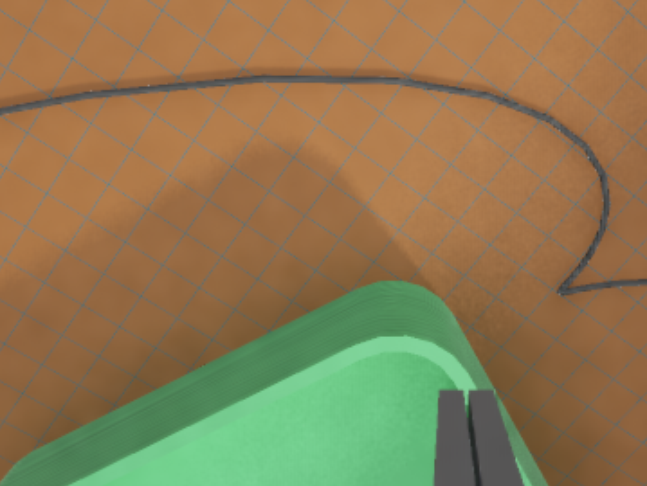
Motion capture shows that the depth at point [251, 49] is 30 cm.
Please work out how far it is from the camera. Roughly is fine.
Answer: 30 cm.
